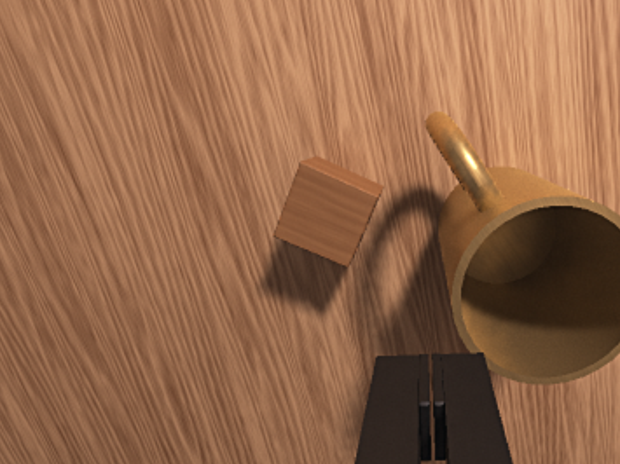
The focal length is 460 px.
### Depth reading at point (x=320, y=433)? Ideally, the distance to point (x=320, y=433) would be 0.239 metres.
Roughly 0.288 metres

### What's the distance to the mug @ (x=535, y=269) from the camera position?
Roughly 0.231 metres

